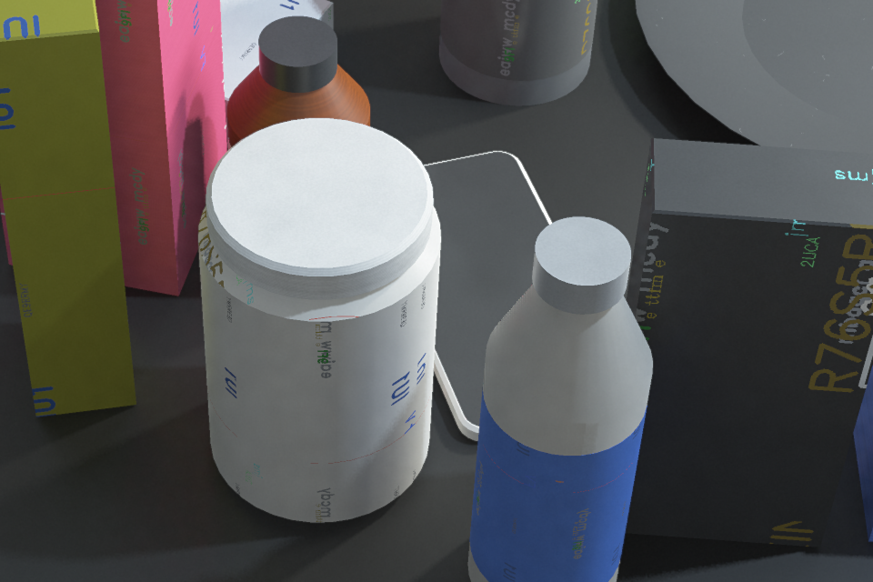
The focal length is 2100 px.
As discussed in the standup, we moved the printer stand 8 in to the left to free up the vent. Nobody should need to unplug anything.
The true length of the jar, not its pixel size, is 6 in.
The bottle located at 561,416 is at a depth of 26 in.
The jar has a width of 3 in.
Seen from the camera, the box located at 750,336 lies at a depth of 28 in.
